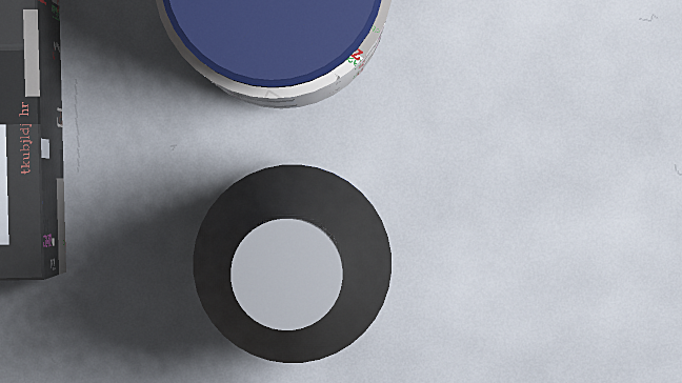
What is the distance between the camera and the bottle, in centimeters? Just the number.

75

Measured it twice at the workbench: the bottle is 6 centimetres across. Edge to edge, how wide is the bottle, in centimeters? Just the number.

6

